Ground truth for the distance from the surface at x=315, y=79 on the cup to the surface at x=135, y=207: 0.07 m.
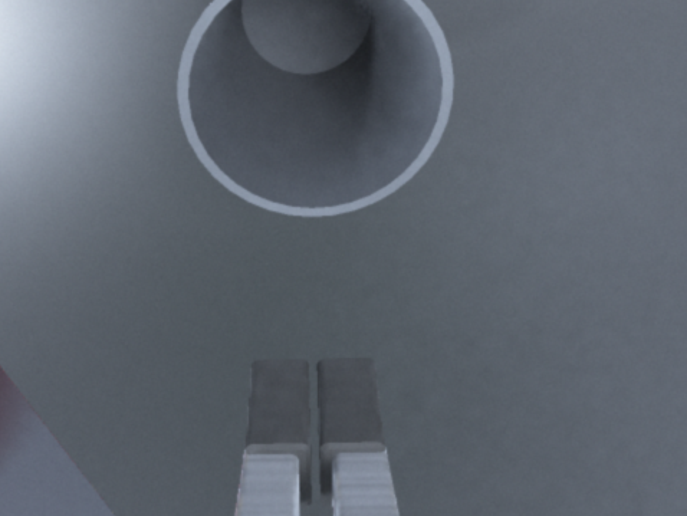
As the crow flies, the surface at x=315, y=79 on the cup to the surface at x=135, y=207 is 0.07 m.
